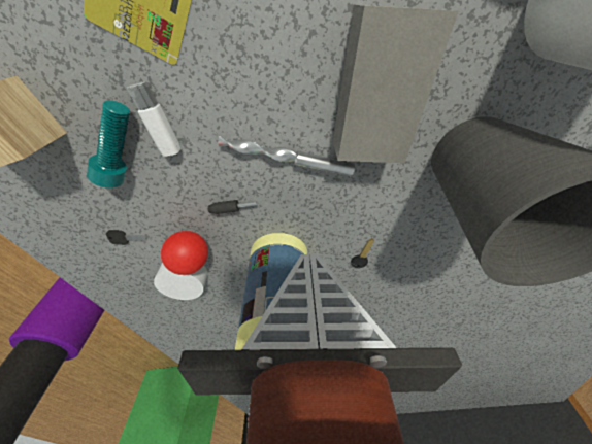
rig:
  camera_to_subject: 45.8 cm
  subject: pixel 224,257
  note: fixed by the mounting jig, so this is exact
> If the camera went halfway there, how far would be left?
22.9 cm
